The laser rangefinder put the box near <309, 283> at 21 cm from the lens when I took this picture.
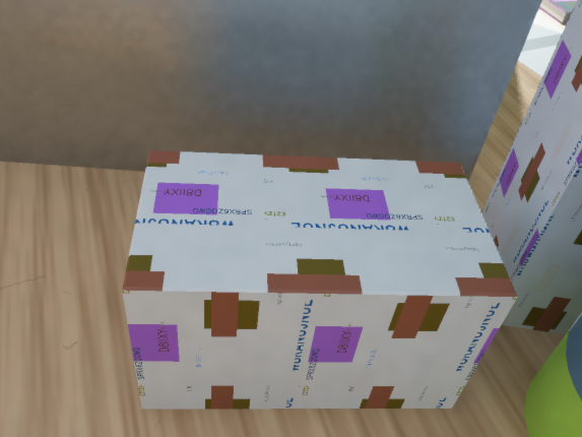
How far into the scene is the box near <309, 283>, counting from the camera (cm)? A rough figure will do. 21
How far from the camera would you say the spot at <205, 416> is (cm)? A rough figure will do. 26
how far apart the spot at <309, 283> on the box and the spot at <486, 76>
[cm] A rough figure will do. 19
